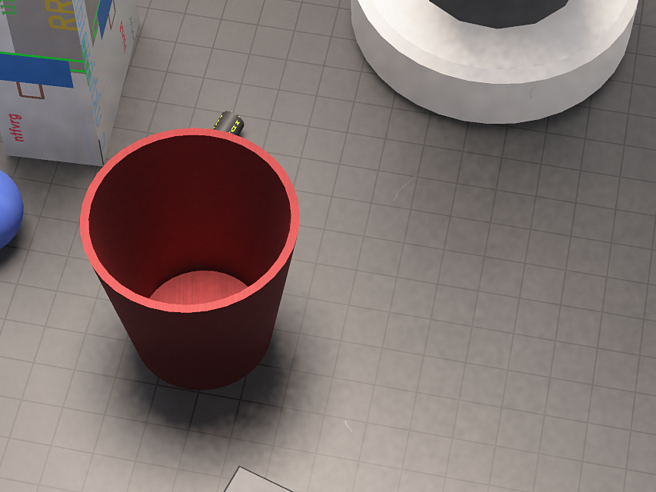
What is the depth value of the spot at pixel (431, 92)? 28 inches.
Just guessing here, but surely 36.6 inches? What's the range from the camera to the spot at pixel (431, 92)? 28 inches.
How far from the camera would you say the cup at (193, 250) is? 26.4 inches.
